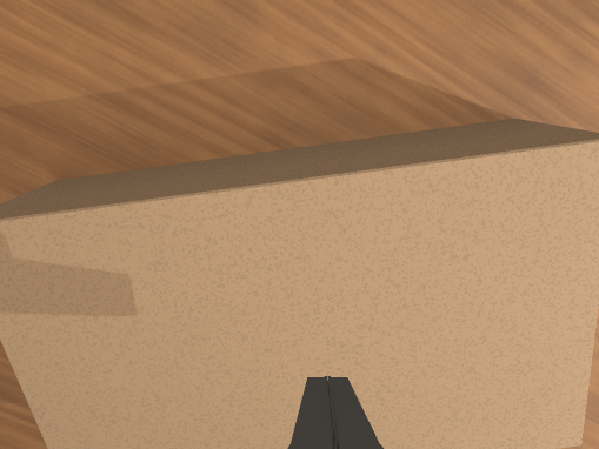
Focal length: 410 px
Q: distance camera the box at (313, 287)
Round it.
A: Looks like 0.17m.
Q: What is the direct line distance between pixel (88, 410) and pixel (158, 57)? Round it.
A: That's roughly 0.17m.
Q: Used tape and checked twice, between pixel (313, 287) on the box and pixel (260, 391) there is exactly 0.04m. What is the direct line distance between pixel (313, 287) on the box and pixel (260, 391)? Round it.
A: 0.04m
